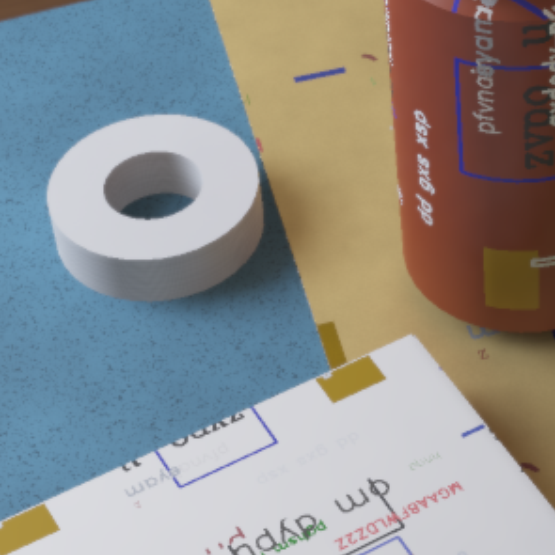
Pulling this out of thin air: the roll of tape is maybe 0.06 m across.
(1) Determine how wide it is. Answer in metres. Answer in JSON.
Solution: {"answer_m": 0.07}
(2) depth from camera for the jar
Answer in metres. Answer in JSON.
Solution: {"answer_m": 0.66}
